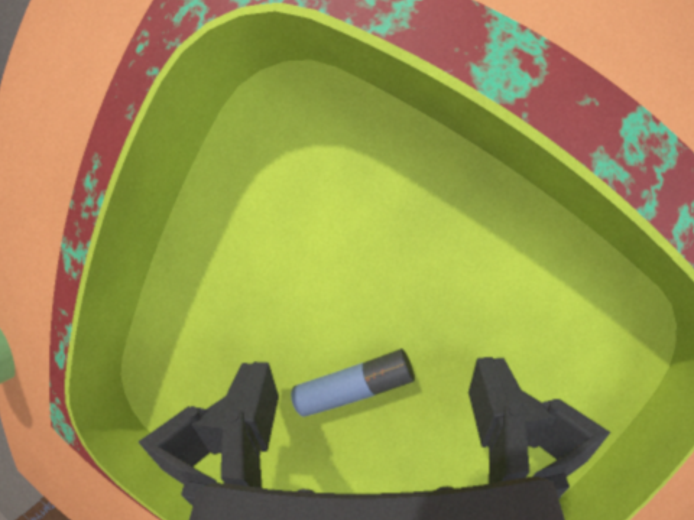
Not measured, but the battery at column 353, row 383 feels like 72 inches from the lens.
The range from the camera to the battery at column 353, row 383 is 5.2 inches.
